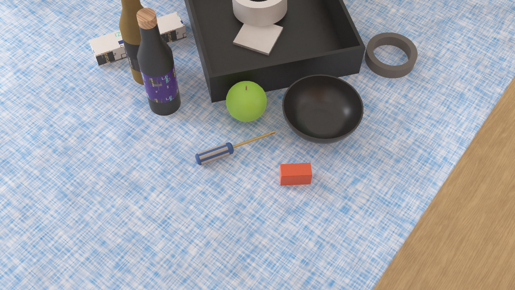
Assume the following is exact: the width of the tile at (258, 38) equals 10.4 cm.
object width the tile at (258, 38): 10.4 cm.
